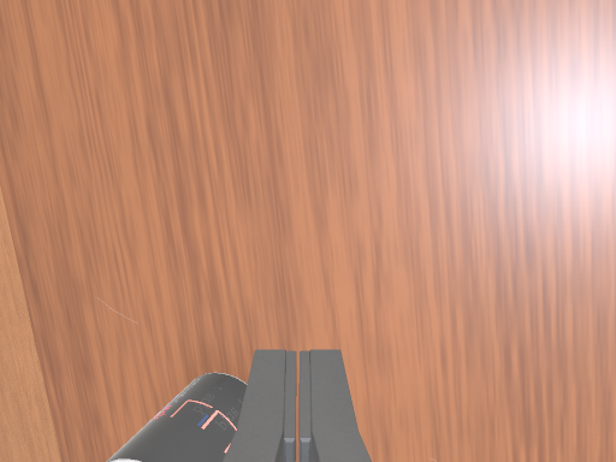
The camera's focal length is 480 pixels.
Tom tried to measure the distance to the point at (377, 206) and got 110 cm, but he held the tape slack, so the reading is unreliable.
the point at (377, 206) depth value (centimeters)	30.3
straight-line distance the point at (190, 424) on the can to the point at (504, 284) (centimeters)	21.1
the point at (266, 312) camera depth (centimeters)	34.2
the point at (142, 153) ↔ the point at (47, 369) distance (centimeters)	22
